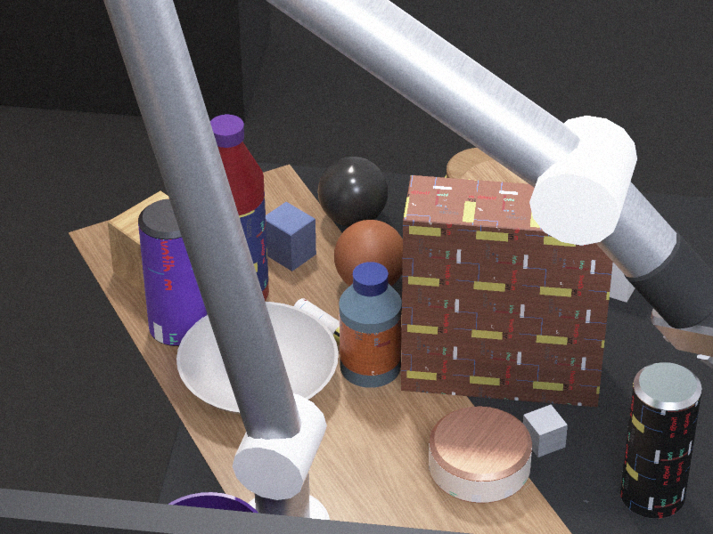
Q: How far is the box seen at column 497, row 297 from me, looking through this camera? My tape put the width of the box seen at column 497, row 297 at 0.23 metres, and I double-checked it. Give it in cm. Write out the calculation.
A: Actual size ≈ 23.0 cm (given)
Edges: (402, 282), (608, 299)
Size in pixels = √((608 − 402)² + (299 − 282)²) = 207 px
Focal length ≈ 1990 px
Distance = focal length × actual size / size in pixels = 1990 × 23.0 / 207 = 221.1 cm
